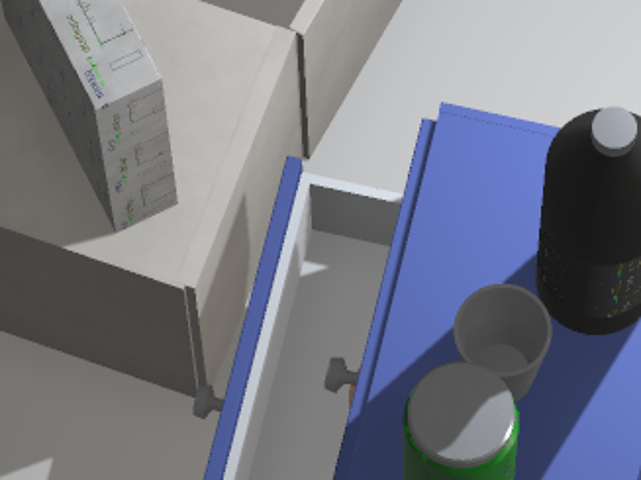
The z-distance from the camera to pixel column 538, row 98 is 3.9 m.
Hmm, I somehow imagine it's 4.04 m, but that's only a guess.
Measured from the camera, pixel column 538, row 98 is 3.9 m away.
